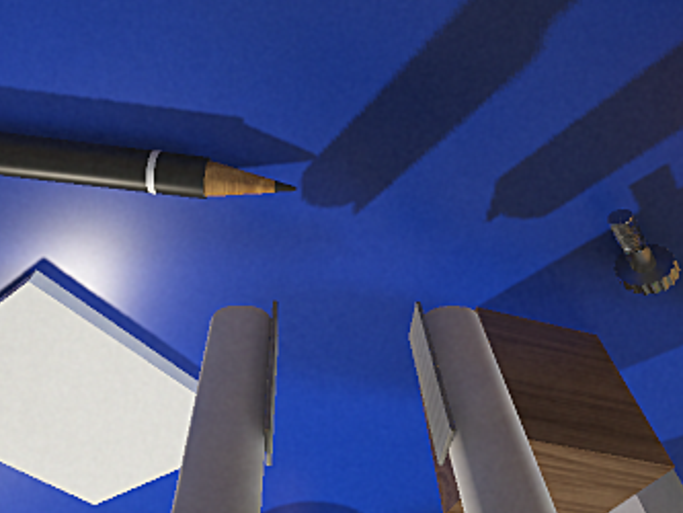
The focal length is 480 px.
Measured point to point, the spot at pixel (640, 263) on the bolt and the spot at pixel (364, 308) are 0.064 m apart.
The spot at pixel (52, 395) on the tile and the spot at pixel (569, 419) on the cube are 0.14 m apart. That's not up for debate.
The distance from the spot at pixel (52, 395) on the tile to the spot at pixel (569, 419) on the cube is 0.14 m.
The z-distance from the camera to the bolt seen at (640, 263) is 0.11 m.
